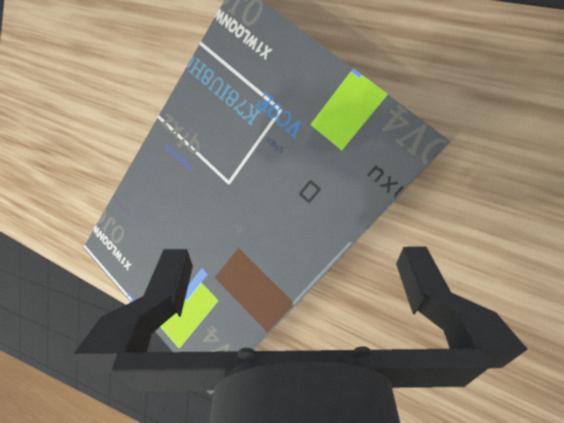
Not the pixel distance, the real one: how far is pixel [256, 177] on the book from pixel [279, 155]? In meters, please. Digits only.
0.02
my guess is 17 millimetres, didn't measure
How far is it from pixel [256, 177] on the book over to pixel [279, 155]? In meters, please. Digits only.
0.02
